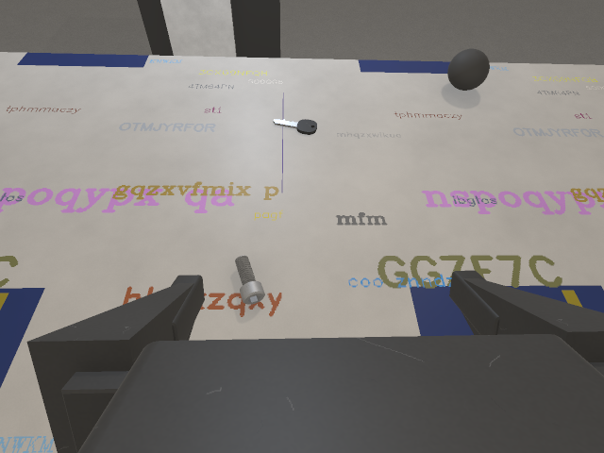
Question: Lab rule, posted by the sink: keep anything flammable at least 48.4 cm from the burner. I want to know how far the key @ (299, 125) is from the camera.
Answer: It's about 37.3 cm away.

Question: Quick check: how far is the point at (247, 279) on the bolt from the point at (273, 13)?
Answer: ~122.8 cm

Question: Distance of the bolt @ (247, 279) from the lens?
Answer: Estimated at 25.4 cm.

